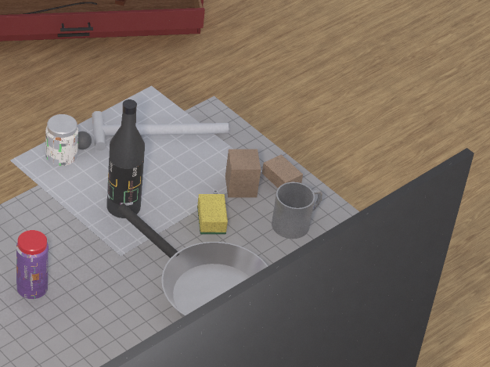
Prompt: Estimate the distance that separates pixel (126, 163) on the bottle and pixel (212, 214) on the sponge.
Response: Somewhere around 23 cm.

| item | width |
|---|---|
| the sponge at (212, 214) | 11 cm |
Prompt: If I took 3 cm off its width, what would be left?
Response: It works out to 8 cm.

